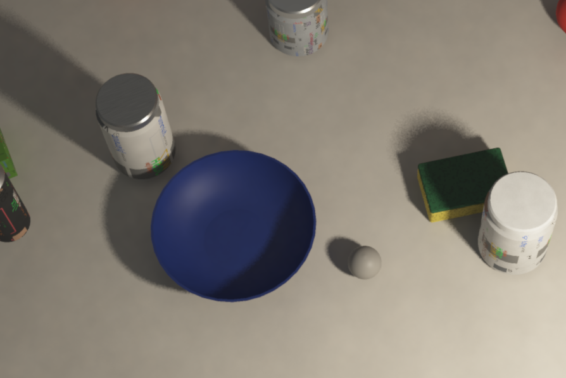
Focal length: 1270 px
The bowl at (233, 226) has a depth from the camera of 155 centimeters.
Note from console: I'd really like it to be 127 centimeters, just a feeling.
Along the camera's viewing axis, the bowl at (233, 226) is 155 centimeters out.
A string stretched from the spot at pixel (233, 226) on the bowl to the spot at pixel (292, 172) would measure 10 centimeters.
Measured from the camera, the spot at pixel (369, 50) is 166 centimeters away.
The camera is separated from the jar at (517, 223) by 140 centimeters.
